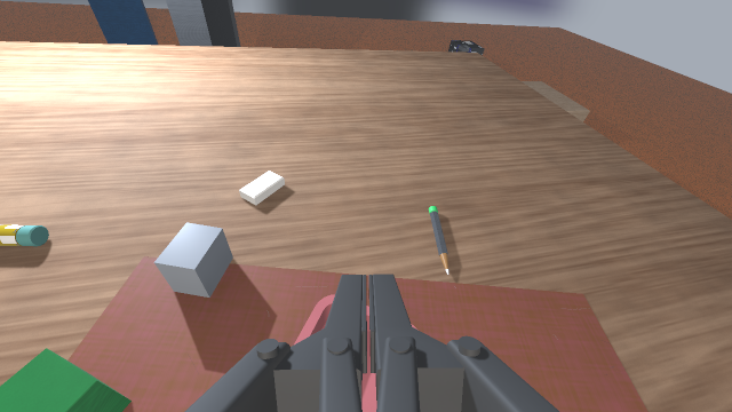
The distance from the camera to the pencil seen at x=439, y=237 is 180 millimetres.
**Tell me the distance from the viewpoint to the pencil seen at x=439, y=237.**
The answer is 180 millimetres.

